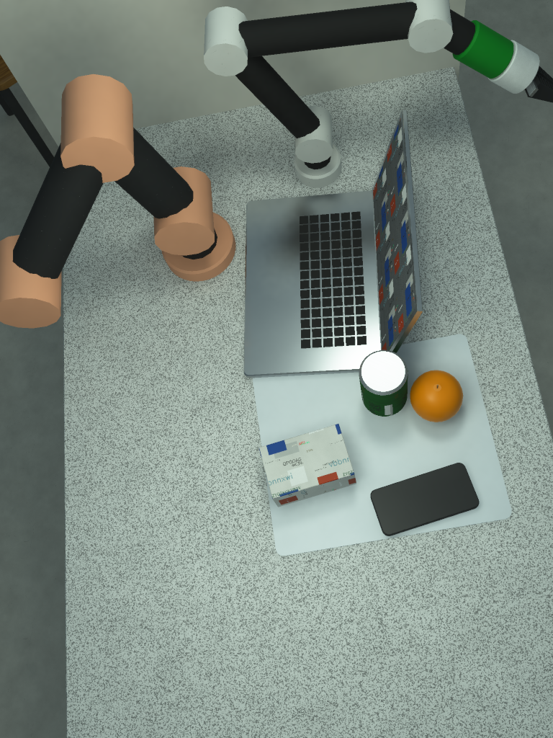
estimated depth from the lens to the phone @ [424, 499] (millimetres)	1209
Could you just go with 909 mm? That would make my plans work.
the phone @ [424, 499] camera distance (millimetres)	1209
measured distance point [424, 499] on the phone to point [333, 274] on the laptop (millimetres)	423
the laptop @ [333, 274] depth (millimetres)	1374
